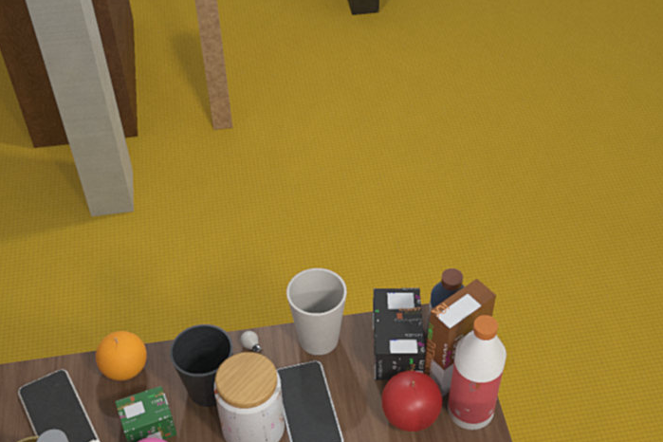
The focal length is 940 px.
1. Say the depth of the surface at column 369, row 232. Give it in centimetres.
280
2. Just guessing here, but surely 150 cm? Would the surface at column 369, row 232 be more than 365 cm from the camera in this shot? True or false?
False.
